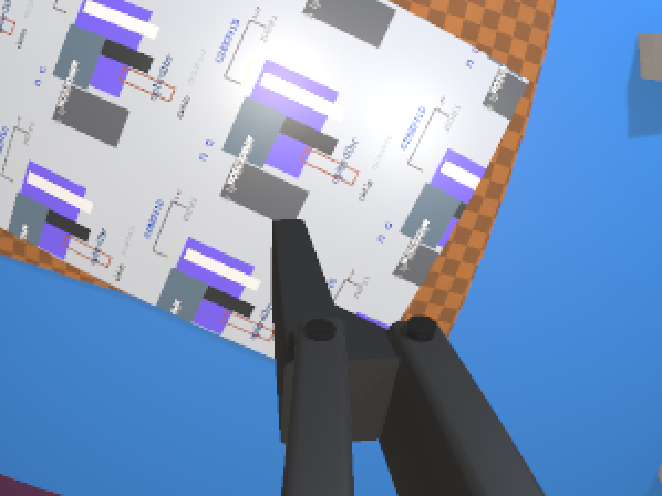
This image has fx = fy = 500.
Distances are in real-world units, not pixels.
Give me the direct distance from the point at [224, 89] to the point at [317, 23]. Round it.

approximately 0.06 m

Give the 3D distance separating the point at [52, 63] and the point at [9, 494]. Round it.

approximately 1.69 m

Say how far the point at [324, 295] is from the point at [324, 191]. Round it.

approximately 0.18 m

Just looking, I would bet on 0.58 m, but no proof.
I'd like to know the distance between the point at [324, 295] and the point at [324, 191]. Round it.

approximately 0.18 m

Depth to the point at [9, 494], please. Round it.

approximately 1.29 m

